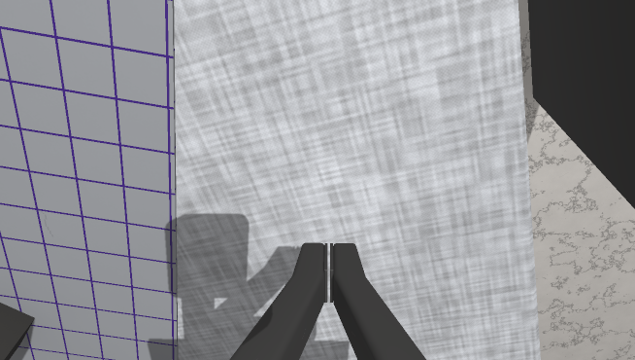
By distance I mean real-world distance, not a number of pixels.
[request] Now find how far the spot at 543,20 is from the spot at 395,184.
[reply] 0.82 m.
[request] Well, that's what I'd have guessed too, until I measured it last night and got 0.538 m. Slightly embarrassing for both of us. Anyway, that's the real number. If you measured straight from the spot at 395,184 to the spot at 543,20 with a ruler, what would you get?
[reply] 0.538 m.
